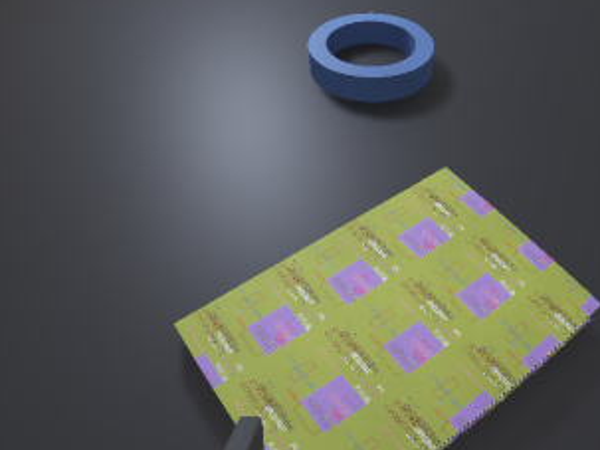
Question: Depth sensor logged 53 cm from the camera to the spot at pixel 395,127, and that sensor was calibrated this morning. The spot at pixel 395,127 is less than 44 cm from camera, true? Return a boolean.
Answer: False

